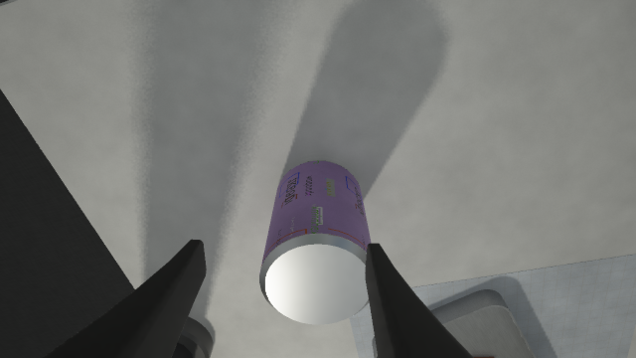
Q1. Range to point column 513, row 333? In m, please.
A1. 0.403 m.

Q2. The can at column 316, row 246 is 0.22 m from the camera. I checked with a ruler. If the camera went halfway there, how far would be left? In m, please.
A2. 0.11 m.

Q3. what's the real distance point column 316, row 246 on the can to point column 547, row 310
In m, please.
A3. 0.315 m.

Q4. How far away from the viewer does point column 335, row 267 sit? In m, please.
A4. 0.227 m.

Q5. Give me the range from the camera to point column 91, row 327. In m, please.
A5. 0.082 m.

